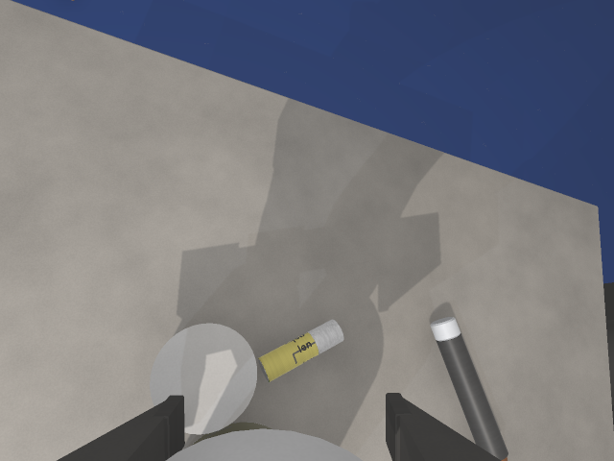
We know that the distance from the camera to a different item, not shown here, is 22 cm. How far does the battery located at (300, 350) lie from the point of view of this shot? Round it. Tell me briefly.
21 cm, roughly.
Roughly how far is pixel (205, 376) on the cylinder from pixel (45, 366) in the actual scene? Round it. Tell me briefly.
Close to 9 cm.
